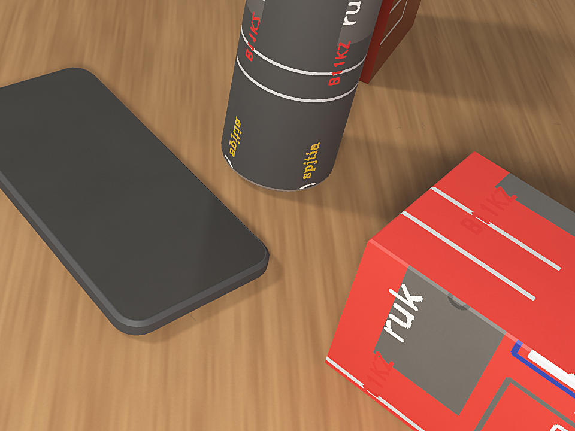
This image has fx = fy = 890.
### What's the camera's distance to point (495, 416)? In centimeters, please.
28.7 centimetres

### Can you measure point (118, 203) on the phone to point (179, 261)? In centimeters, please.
3.9 centimetres

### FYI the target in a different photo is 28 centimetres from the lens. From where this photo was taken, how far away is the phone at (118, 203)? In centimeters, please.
36.1 centimetres

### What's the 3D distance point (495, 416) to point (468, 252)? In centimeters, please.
5.4 centimetres

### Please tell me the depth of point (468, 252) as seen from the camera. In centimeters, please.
29 centimetres

